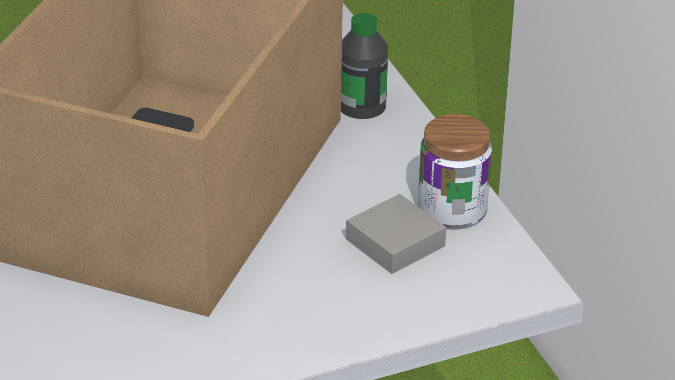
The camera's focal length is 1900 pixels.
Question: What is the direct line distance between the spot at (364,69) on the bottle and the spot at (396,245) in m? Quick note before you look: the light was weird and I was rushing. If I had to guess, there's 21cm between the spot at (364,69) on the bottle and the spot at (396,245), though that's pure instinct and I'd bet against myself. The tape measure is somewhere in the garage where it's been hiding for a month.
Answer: ~0.28 metres

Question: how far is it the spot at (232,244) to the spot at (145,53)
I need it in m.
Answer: ~0.39 metres

